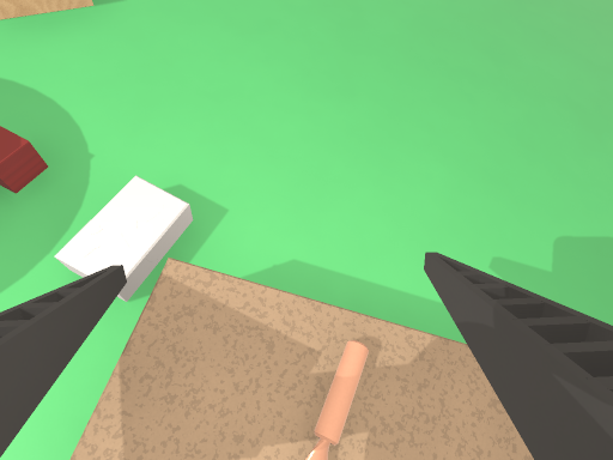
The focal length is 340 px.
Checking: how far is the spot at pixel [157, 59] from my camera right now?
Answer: 24 centimetres
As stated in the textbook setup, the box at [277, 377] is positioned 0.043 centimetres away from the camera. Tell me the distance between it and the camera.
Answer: It looks closer to 11.2 centimetres, so I'd double-check that 0.043 centimetres.
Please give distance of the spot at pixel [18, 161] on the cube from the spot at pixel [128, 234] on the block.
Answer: 7.1 centimetres
